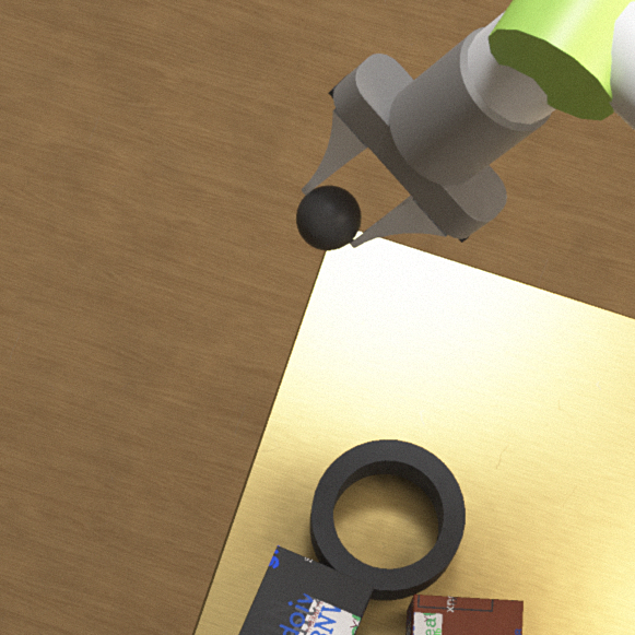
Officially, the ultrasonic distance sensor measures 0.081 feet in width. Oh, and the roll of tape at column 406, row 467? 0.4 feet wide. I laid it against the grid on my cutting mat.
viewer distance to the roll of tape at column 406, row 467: 6.2 feet.
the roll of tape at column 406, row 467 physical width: 0.4 feet.
